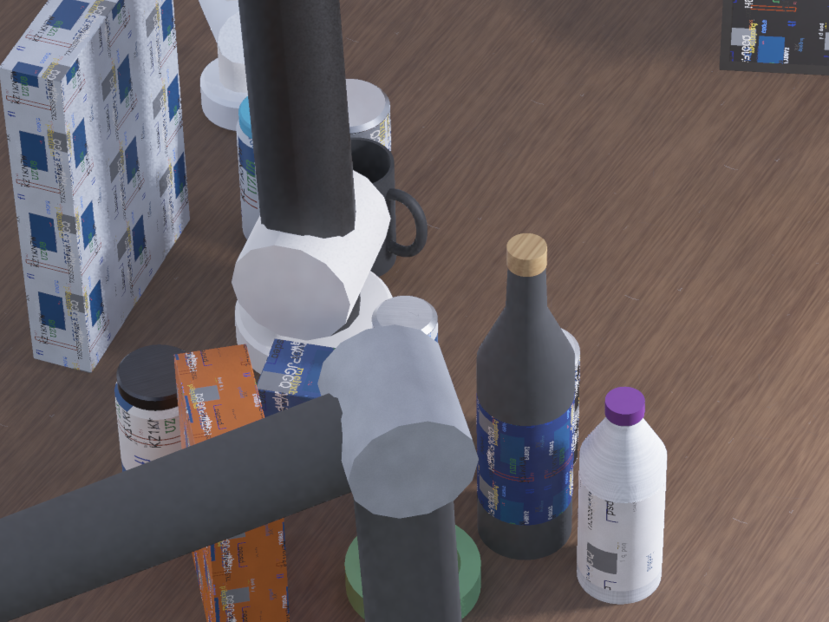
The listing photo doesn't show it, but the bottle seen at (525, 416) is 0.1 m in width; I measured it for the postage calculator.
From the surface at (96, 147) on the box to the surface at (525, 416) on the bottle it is 0.59 m.
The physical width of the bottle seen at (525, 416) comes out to 0.1 m.
